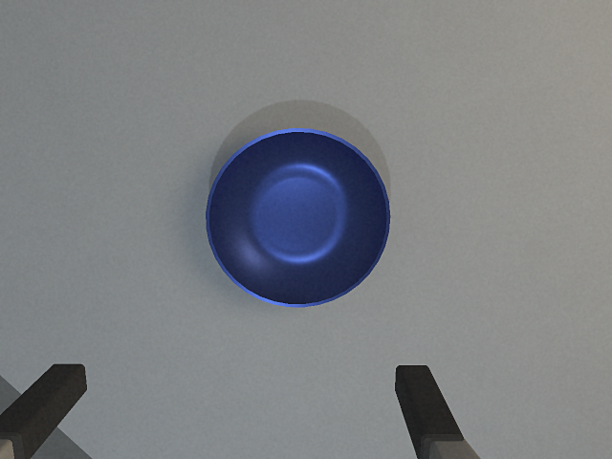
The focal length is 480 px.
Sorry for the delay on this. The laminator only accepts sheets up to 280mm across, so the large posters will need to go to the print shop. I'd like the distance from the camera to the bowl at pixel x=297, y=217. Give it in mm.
426 millimeters
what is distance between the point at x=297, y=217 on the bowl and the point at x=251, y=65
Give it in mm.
134 millimeters
